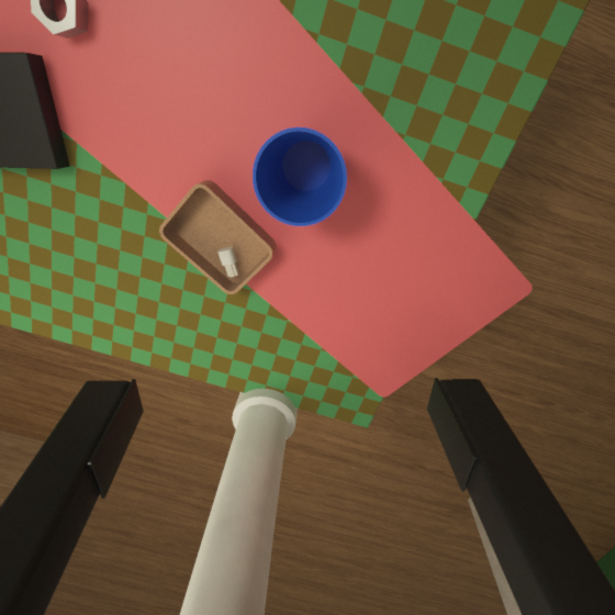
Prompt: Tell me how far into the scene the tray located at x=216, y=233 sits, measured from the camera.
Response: Roughly 43.5 cm

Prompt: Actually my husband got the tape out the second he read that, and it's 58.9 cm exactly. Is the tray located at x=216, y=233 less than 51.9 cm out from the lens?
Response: No

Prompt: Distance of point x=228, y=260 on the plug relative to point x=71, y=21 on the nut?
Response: Roughly 34.1 cm

